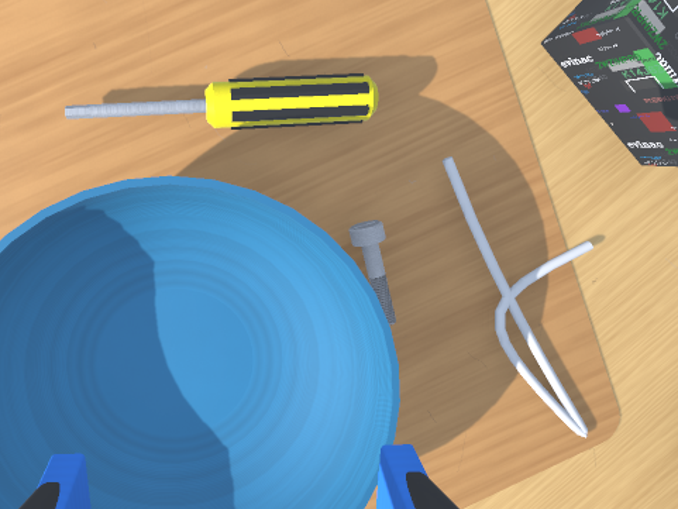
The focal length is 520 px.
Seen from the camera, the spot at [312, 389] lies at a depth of 24.5 centimetres.
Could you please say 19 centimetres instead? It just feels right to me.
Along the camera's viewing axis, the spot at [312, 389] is 24.5 centimetres out.
